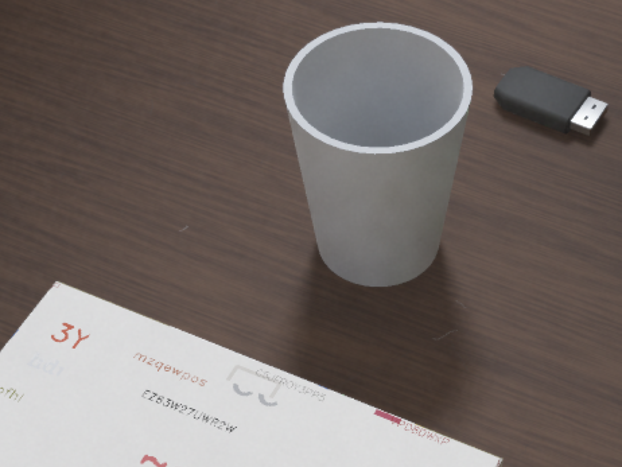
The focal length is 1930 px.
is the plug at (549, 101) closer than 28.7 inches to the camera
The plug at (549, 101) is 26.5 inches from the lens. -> yes
